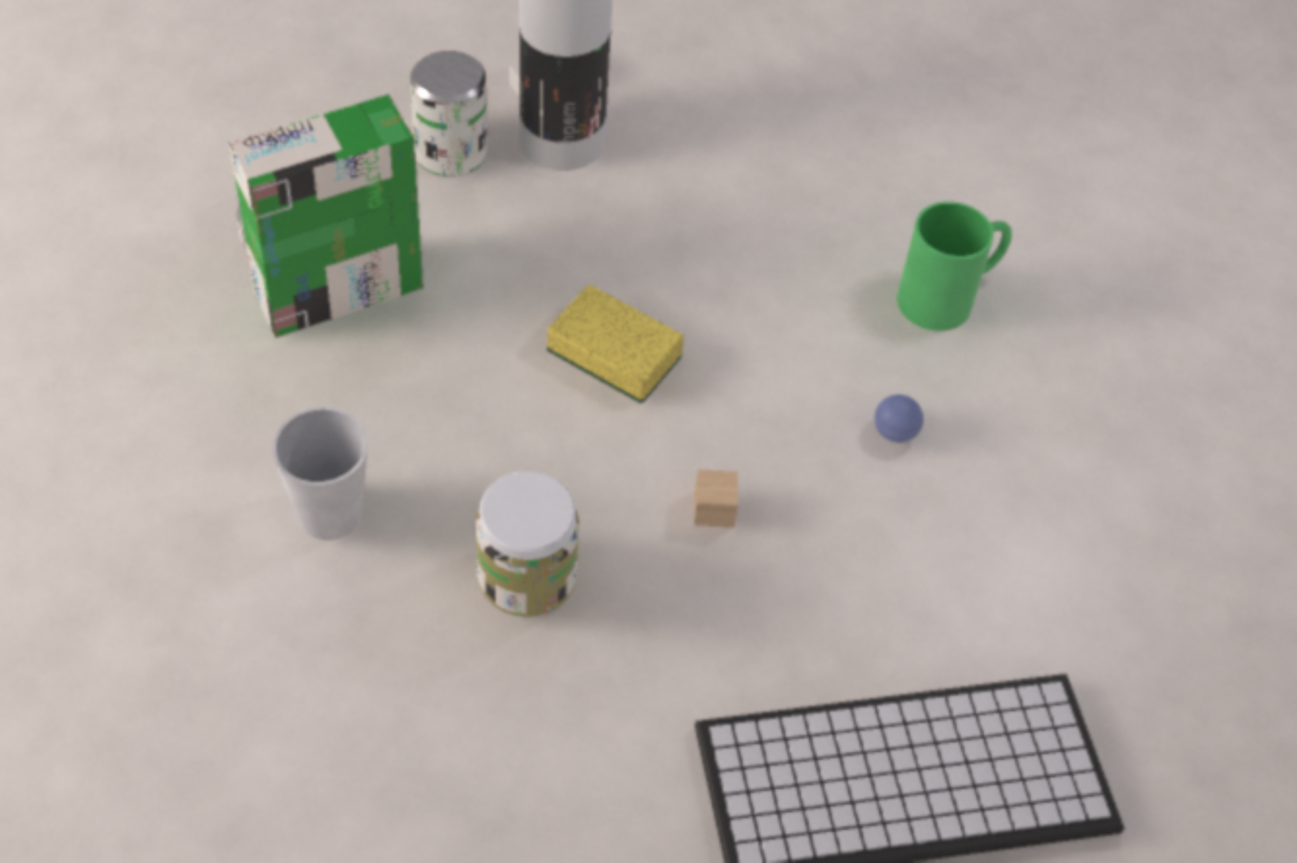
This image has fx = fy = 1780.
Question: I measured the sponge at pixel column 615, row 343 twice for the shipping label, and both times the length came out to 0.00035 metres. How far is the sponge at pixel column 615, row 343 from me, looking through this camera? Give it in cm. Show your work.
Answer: 0.00035 metres can't be right, so I'll go by the picture.
True span ≈ 11.3 cm
Edges: (560, 313), (668, 372)
Apparent span = √((668 − 560)² + (372 − 313)²) = 123 px
Distance = focal length × true span / apparent span = 1780 × 11.3 / 123 = 163.5 cm
